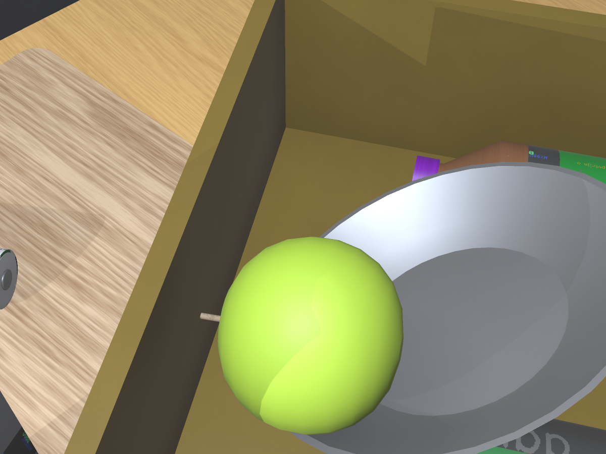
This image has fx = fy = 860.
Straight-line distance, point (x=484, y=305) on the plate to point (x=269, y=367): 11.9 centimeters.
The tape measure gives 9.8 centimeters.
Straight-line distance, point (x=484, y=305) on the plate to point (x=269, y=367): 9.8 centimeters.
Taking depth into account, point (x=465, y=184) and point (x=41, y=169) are 22.2 centimeters apart.
